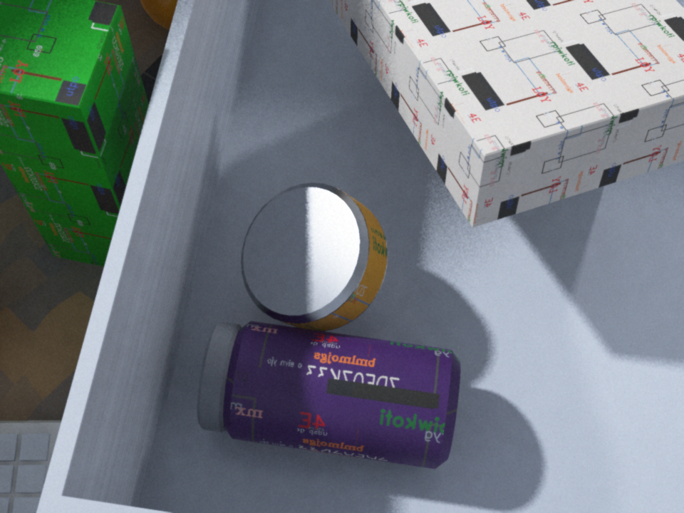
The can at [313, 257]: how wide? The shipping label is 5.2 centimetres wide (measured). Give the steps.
Depth: about 59.7 cm
Endpoints: (251, 222), (376, 294)
Apparent size = sqrt((376 - 251)^2 + (294 - 222)^2) = 144 px
Focal length: about 1010 px
Real size = depth * apparent size / focal length = 59.7 * 144 / 1010 = 8.5 cm
